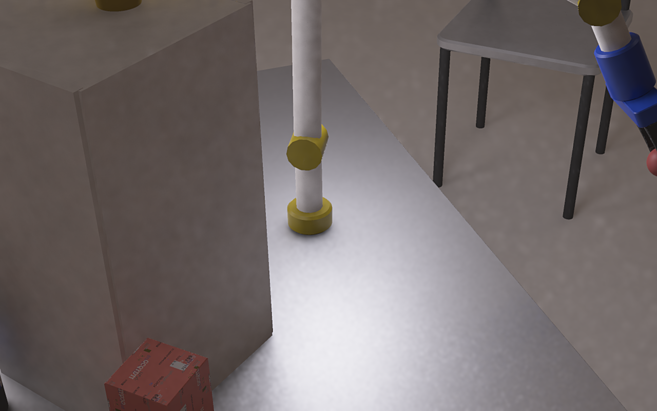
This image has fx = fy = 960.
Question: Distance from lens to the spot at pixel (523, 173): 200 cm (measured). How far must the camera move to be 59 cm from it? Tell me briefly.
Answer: That comes to 141 cm.

